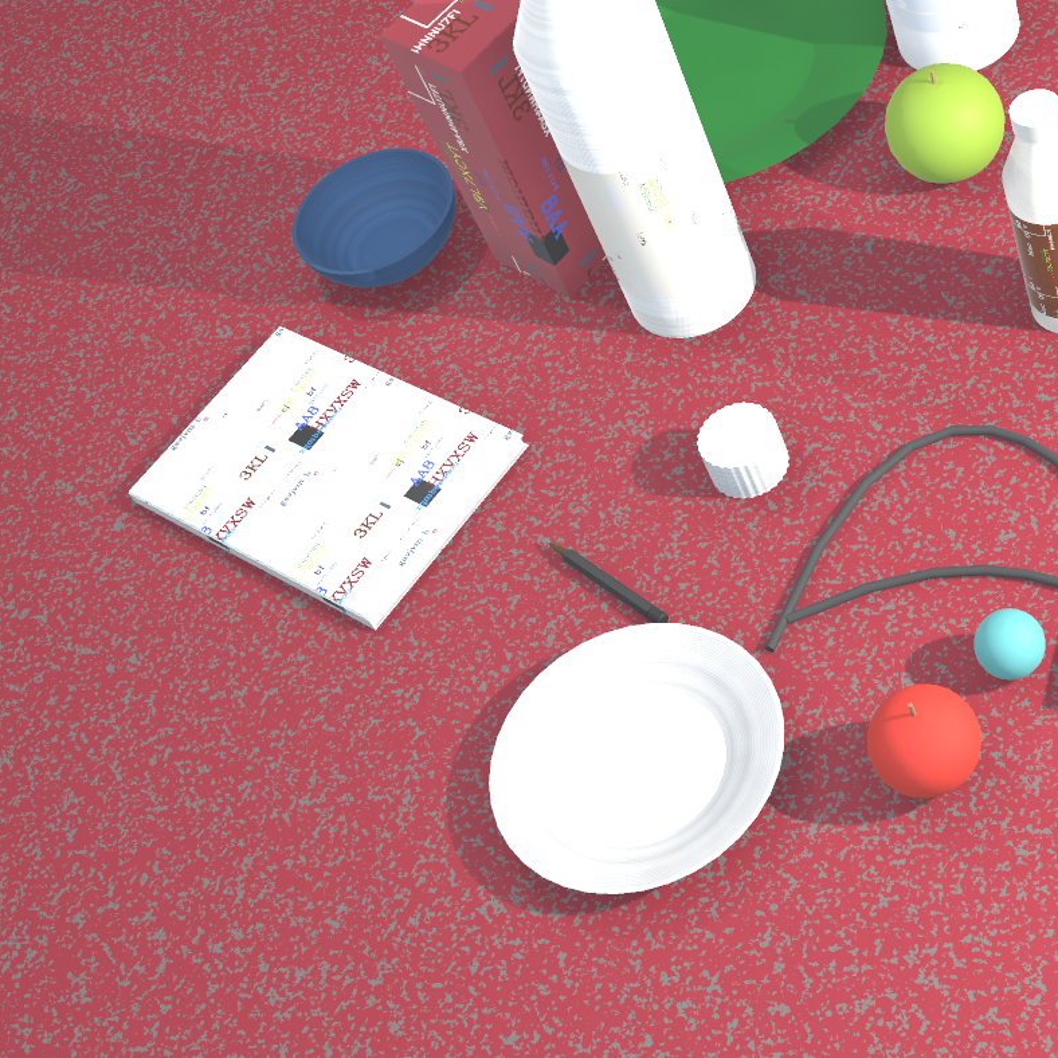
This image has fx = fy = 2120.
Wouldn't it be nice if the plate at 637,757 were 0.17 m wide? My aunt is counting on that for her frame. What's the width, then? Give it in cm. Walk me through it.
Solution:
Depth ≈ 120.1 cm
Edge pixels: (498, 827), (773, 689)
Apparent size = √((773 − 498)² + (827 − 689)²) = 308 px
Real size = depth × apparent size ÷ focal length = 120.1 × 308 ÷ 2120 = 17.4 cm
